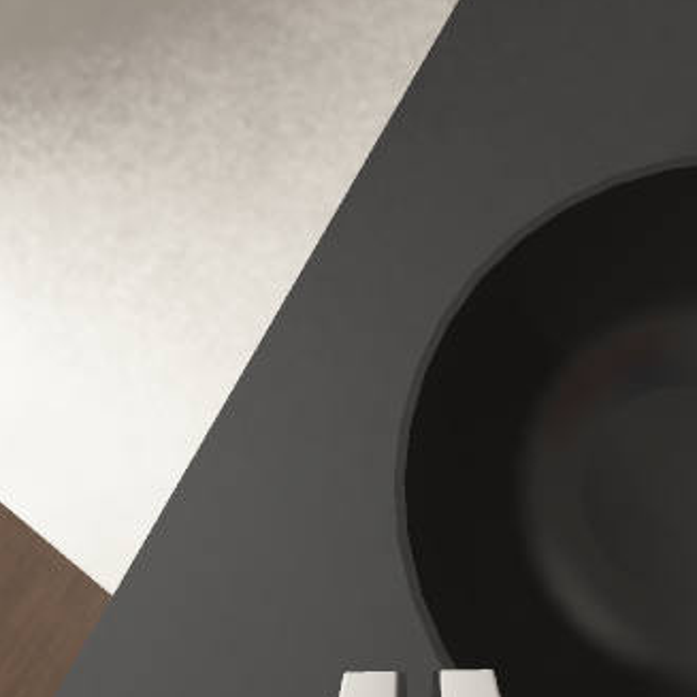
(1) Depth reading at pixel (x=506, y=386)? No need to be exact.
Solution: ~0.25 metres
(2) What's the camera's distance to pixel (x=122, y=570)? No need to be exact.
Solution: ~0.3 metres
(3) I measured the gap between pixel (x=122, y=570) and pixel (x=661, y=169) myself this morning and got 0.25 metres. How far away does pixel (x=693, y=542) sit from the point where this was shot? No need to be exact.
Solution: ~0.25 metres
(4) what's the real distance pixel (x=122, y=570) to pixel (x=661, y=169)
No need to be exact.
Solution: 0.25 metres
